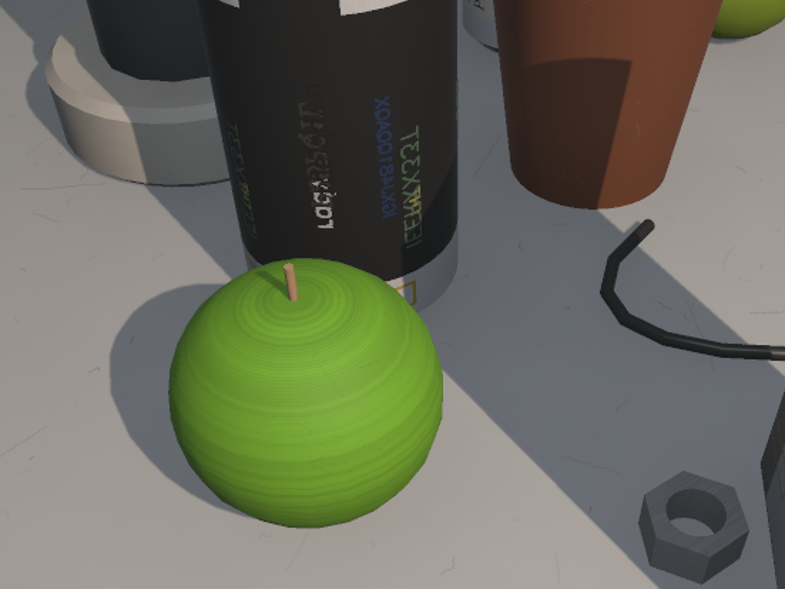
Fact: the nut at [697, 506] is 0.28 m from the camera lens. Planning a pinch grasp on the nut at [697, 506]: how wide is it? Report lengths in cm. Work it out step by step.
Depth ≈ 28.0 cm (your figure)
Endpoints: (641, 510), (743, 544)
Span in pixels = sqrt((743 - 641)^2 + (544 - 510)^2) = 108 px
Focal length ≈ 1030 px
Real span = depth * span in pixels / focal length = 28.0 * 108 / 1030 = 2.9 cm
